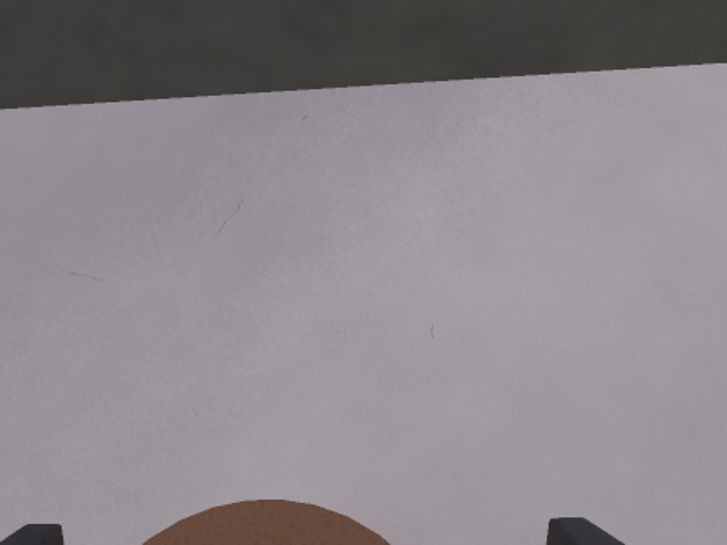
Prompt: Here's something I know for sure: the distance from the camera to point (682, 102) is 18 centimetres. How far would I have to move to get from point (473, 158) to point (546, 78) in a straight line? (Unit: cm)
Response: Roughly 3 centimetres

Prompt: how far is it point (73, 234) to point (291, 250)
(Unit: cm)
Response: Roughly 6 centimetres

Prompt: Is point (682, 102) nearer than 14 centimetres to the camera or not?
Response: No

